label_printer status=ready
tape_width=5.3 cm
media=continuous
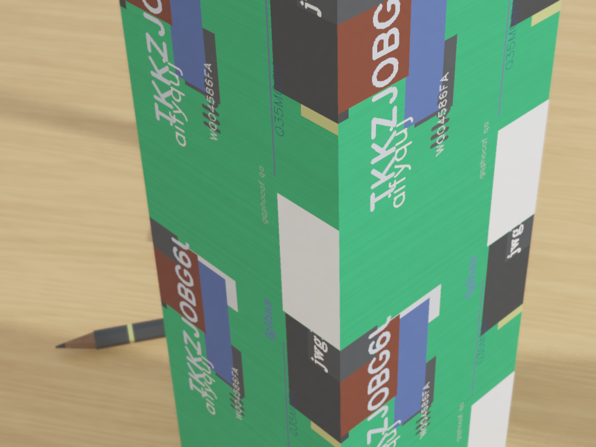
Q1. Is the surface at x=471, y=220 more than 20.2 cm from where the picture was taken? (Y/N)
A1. Y

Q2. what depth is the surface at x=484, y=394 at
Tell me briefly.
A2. Roughly 33.1 cm.

